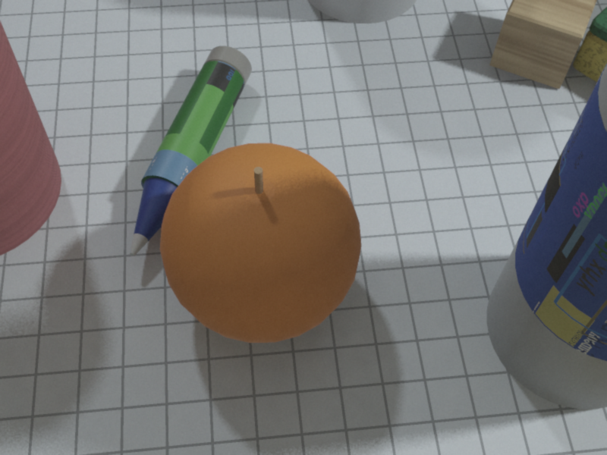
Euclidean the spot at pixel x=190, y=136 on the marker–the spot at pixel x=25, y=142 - 60 mm.
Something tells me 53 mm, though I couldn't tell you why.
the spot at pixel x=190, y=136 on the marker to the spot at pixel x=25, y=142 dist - 60 mm.
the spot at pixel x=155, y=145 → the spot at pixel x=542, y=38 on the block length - 163 mm.
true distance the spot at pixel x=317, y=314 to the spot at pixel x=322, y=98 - 121 mm.
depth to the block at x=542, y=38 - 316 mm.
